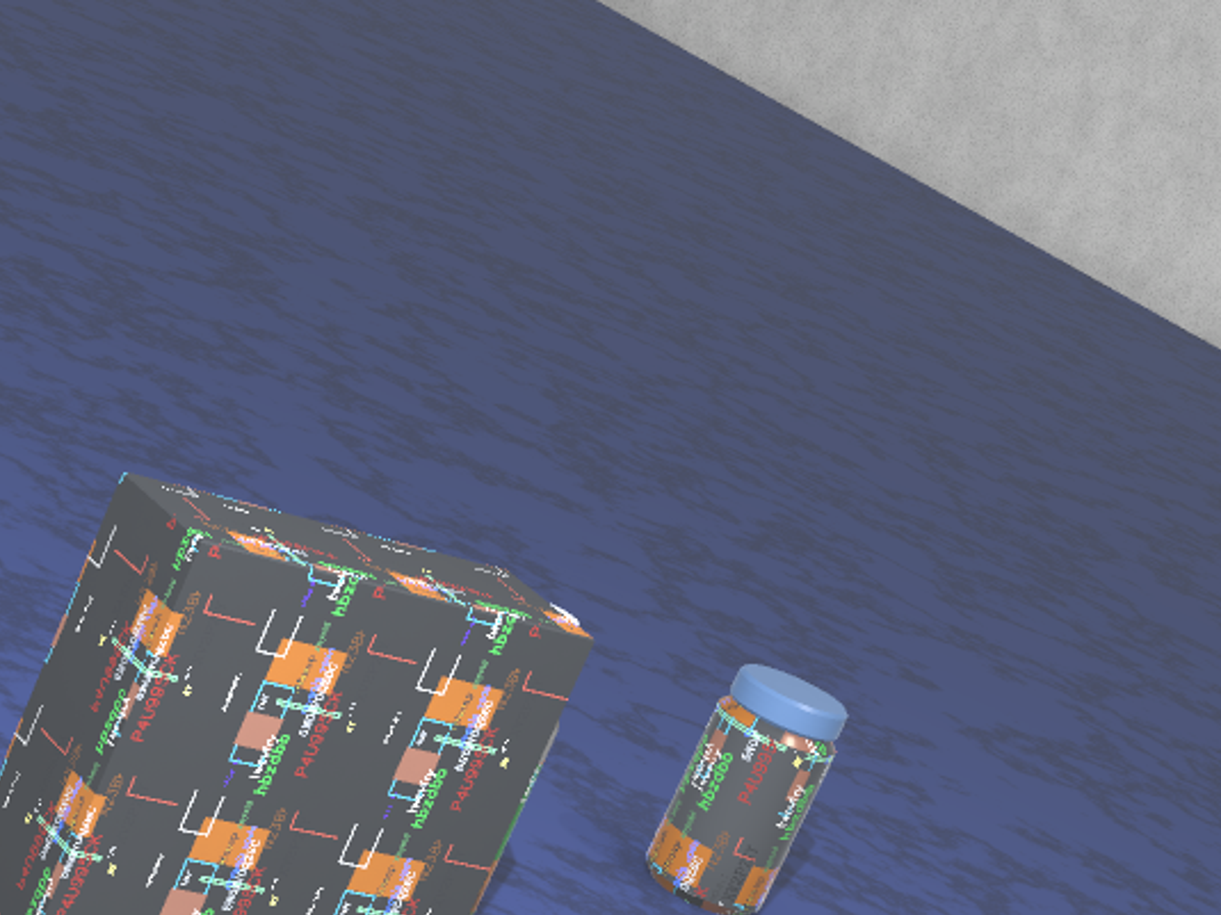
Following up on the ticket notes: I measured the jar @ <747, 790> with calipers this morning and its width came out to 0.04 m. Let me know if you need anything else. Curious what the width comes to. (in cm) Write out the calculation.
Actual size ≈ 4.0 cm (from the question)
There's nothing to calculate: the width is 4.0 cm.
